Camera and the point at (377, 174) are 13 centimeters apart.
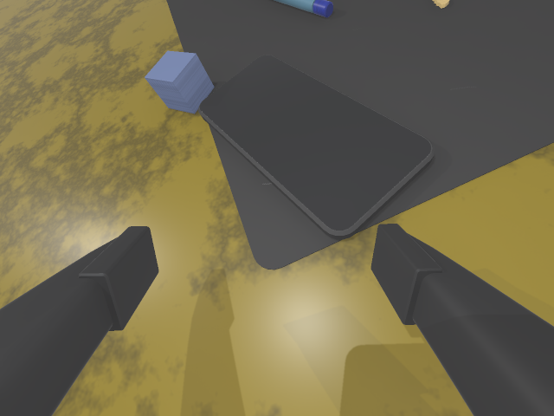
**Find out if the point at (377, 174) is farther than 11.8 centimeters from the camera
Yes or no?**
Yes

